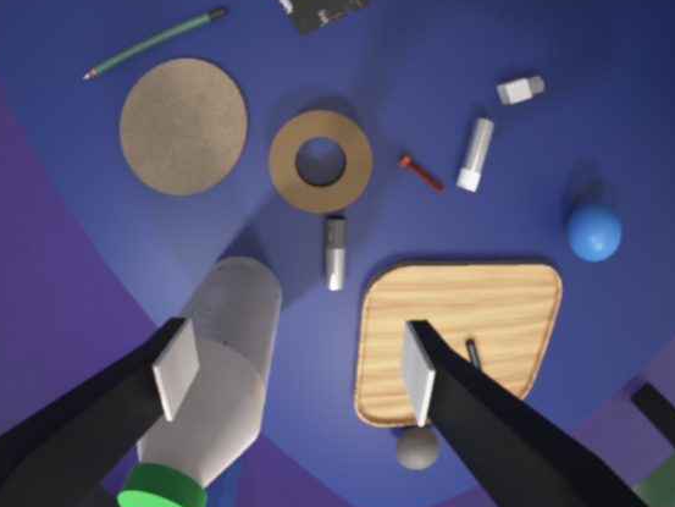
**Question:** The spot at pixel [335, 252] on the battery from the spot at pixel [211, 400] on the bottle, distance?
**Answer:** roughly 5 inches

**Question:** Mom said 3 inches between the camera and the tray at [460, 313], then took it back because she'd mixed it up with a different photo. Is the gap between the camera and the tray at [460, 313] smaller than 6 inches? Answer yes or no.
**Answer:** no

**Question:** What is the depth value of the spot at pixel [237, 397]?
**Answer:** roughly 5 inches

